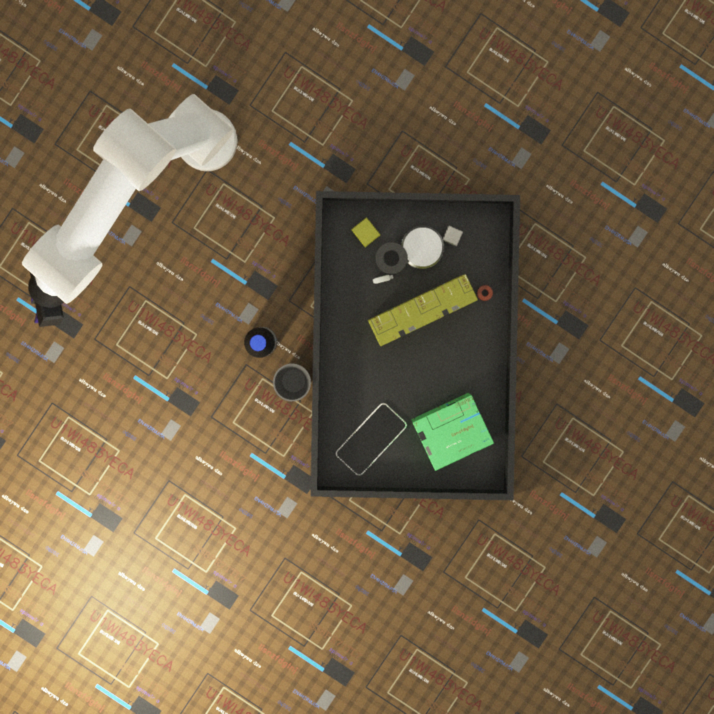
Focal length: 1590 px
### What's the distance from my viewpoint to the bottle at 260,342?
3.05 m.

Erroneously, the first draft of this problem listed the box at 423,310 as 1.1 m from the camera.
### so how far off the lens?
3.02 m.

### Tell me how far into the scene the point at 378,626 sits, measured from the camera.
3.21 m.

